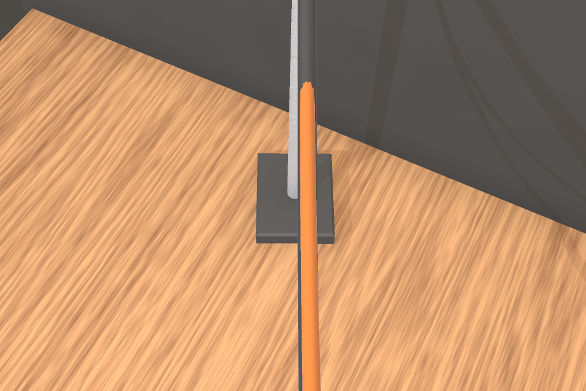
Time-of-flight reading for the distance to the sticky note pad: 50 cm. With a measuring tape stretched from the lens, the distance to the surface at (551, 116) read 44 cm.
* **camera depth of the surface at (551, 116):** 44 cm
